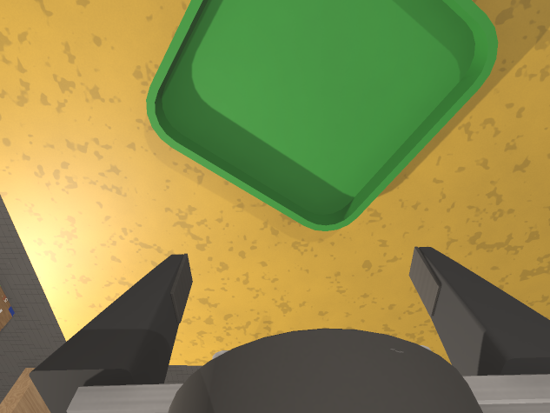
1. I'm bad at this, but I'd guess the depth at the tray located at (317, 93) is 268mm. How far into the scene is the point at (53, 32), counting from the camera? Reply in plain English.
Relative to the camera, the point at (53, 32) sits at a depth of 184mm.
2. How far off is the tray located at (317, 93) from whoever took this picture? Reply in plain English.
The camera sees the tray located at (317, 93) at a depth of 194mm.
